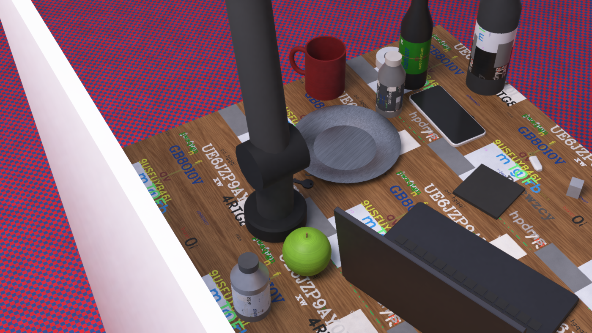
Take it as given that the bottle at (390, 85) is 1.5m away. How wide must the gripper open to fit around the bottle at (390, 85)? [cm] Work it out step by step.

Depth = 150.0 cm, as given
Endpoints: (377, 83), (404, 85)
Size in pixels = sqrt((404 - 377)^2 + (85 - 83)^2) = 27 px
Focal length: about 820 px
True size = depth * size in pixels / focal length = 150.0 * 27 / 820 = 4.9 cm
